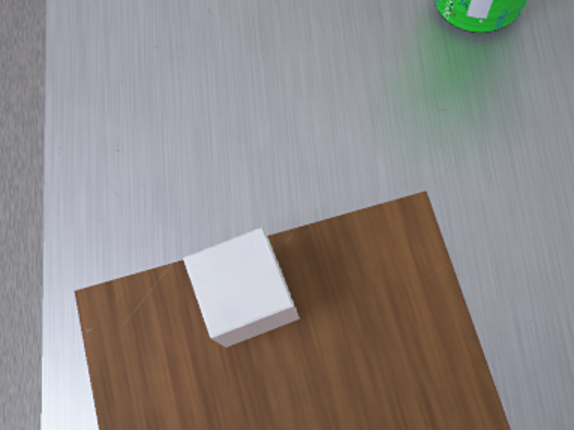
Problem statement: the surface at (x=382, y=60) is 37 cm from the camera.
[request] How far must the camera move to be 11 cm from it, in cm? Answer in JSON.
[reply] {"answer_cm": 26}
